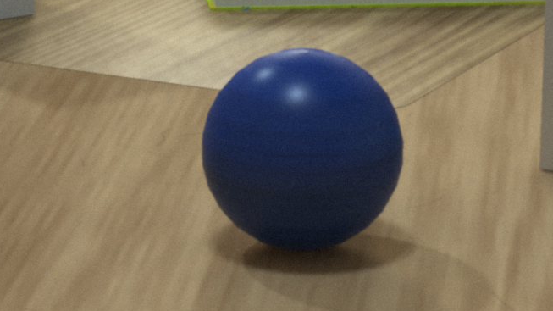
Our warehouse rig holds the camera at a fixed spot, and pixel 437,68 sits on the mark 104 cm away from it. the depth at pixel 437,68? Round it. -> 104 cm
